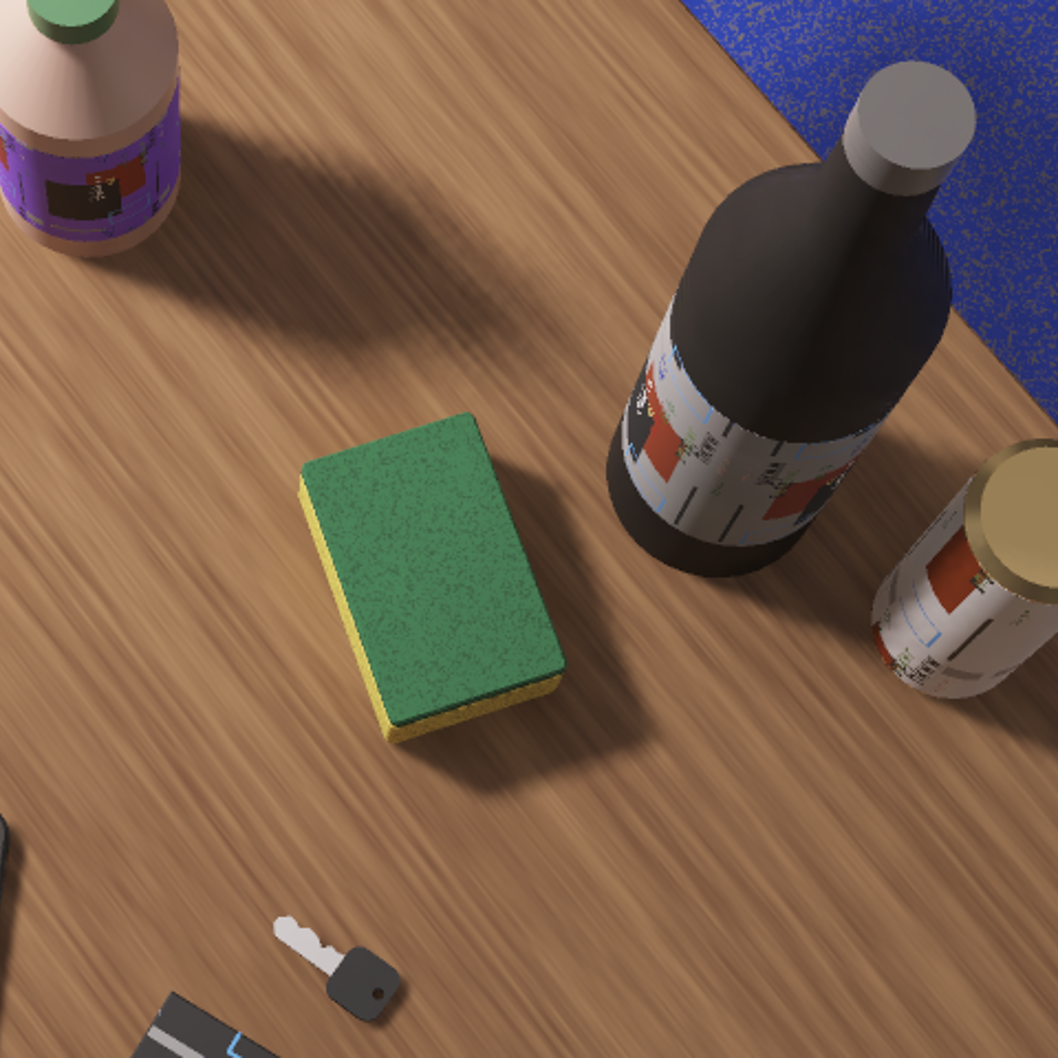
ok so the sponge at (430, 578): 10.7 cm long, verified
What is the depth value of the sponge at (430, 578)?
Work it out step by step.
Real span = 10.7 cm (as stated)
Endpoints: (383, 439), (480, 713)
Span in the image = √((480 − 383)² + (713 − 439)²) = 291 px
Focal length ≈ 2830 px
Distance from the camera = focal length × real span / span in the image = 2830 × 10.7 / 291 = 104.1 cm
